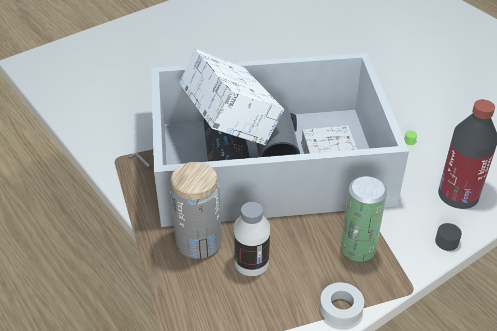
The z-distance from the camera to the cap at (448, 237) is 105.2 centimetres.
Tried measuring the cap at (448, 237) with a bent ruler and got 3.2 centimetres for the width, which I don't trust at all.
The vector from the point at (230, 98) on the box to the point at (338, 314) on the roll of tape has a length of 34.5 centimetres.
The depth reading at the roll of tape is 95.7 centimetres.
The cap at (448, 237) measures 3.4 centimetres across.
